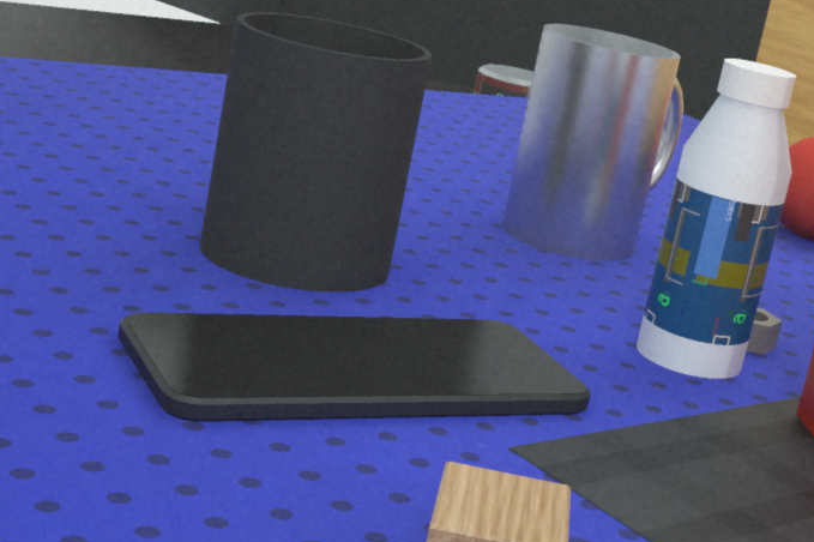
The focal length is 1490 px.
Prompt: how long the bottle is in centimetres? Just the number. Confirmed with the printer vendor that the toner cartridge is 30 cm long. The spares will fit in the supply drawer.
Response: 13.1

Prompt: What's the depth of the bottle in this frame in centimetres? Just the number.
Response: 60.4

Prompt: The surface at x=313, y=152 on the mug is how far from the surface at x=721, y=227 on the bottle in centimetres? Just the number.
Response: 16.7

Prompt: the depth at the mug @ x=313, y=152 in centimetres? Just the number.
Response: 59.9

